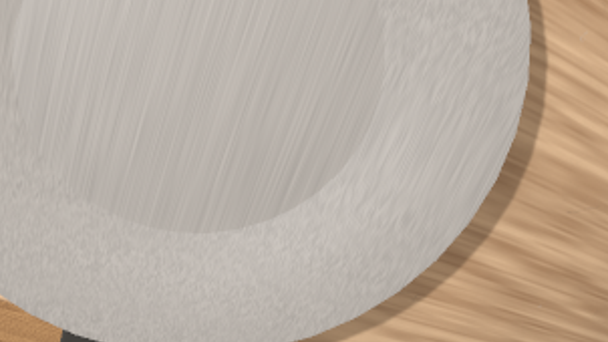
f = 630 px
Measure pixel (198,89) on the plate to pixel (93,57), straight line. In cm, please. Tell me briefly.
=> approx 3.8 cm
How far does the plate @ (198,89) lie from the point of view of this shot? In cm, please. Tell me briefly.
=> I'd estimate 21.4 cm.
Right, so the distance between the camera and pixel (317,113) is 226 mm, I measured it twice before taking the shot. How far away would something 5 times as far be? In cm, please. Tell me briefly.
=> That comes to 113 cm.
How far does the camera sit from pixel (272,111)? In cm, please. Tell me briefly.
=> 22.3 cm.
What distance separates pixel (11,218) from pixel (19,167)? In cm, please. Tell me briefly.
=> Straight line: 2 cm.
